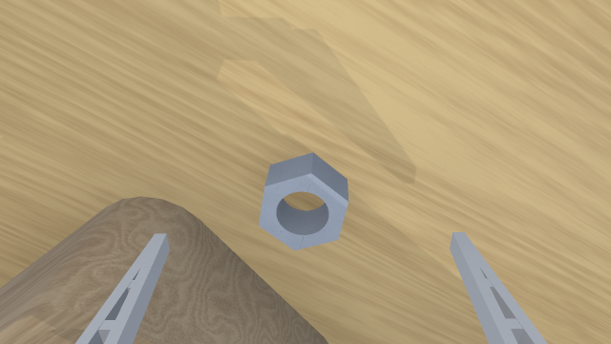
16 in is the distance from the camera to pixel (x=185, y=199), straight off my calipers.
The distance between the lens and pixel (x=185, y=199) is 16 in.
